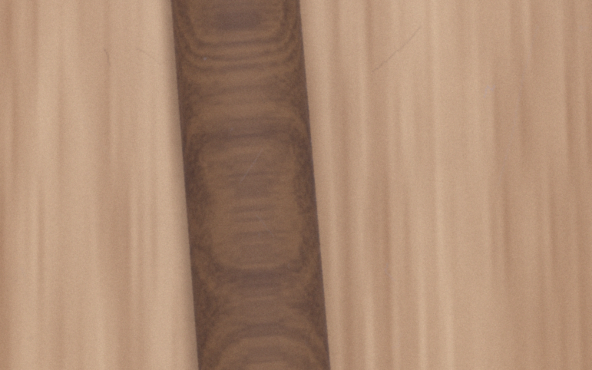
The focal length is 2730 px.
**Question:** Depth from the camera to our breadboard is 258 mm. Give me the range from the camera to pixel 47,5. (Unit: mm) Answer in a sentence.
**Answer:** Its depth is about 545 mm.

